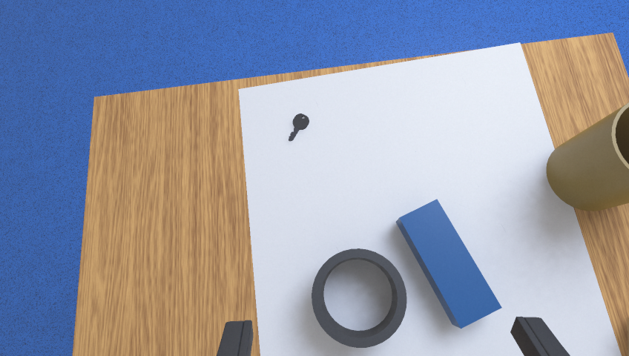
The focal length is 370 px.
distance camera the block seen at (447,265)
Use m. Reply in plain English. Roughly 0.378 m.
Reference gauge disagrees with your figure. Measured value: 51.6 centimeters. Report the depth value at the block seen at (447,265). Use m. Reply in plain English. That's given as 0.516 m.
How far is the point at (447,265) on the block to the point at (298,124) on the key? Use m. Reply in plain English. It comes to 0.326 m.
